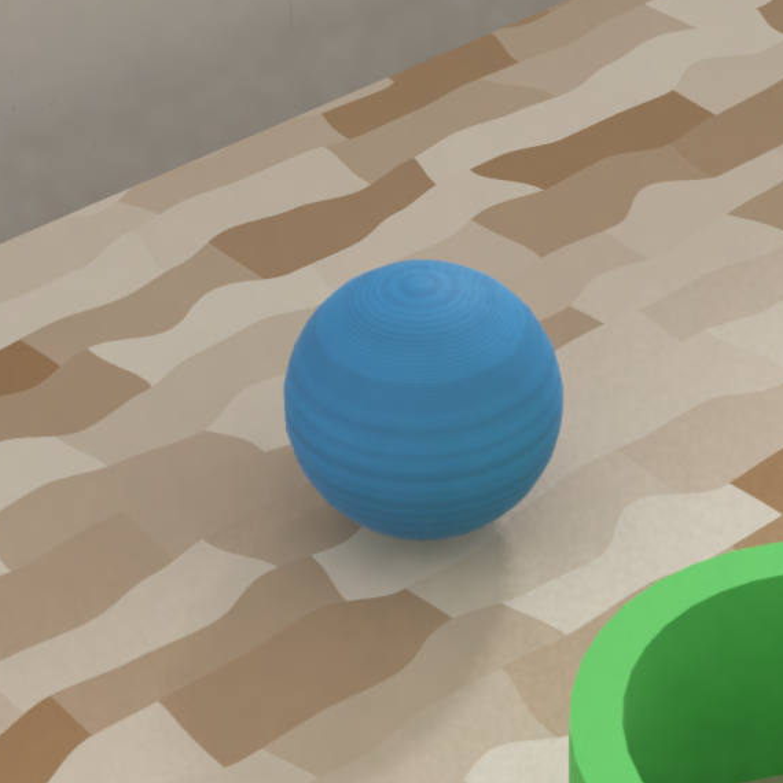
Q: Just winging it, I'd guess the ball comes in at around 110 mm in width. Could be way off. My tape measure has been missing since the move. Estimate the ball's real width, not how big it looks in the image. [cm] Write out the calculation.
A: Depth ≈ 54.1 cm
Edges: (285, 399), (562, 399)
Size in the image = 562 - 285 = 277 px
Focal length ≈ 2730 px
True size = depth * size in the image / focal length = 54.1 * 277 / 2730 = 5.5 cm
